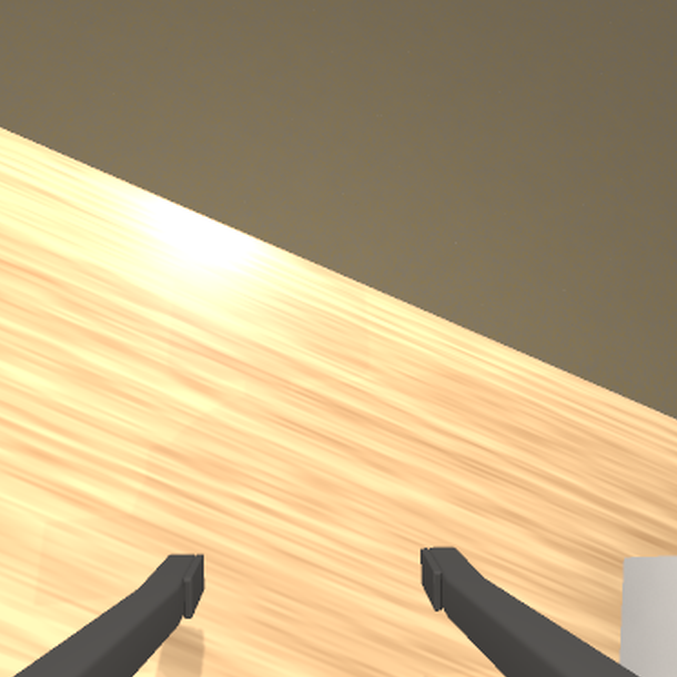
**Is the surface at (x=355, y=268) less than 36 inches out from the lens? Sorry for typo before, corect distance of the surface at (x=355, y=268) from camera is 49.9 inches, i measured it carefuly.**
nope

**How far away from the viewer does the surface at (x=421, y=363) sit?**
It's 8.6 inches away.

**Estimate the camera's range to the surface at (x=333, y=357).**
It's 8.2 inches away.

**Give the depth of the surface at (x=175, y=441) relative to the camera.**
The camera is 7.1 inches from the surface at (x=175, y=441).

